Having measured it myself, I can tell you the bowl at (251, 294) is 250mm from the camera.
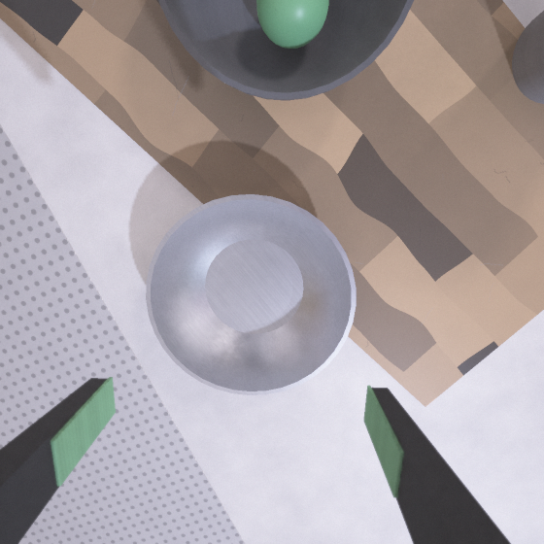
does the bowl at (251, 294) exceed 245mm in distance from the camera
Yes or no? yes
